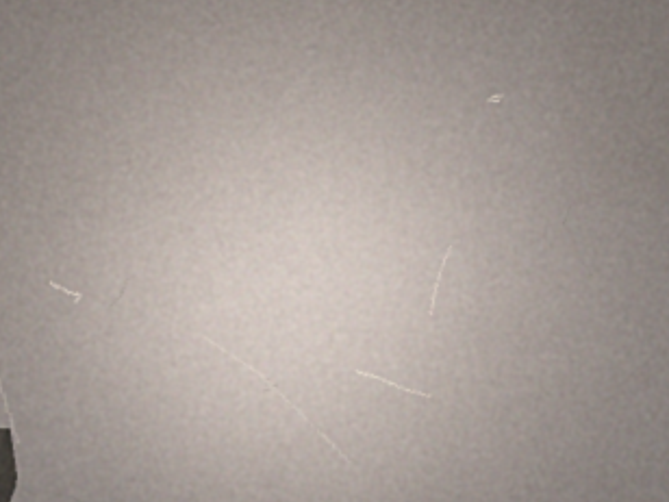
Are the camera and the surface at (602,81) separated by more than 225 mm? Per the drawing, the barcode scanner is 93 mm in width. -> no
